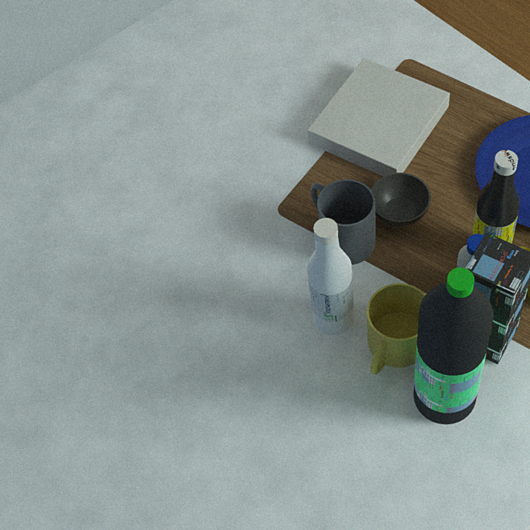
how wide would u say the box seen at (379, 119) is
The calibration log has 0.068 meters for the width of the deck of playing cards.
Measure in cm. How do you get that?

Depth ≈ 151.3 cm
Opposite edges: (333, 97), (425, 138)
Apparent size = √((425 − 333)² + (138 − 97)²) = 101 px
Focal length ≈ 920 px
Actual size = depth × apparent size ÷ focal length = 151.3 × 101 ÷ 920 = 16.6 cm
